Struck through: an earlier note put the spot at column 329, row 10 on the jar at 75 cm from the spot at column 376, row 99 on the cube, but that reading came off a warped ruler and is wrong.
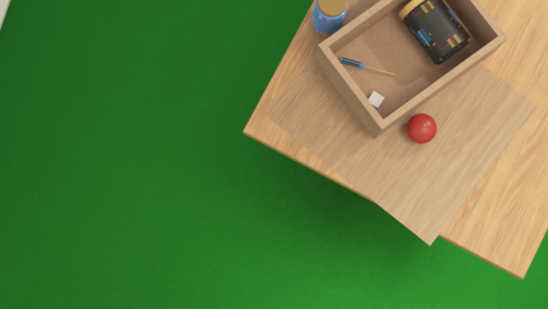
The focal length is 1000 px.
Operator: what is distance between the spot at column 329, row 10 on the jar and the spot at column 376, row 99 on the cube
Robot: approx. 21 cm
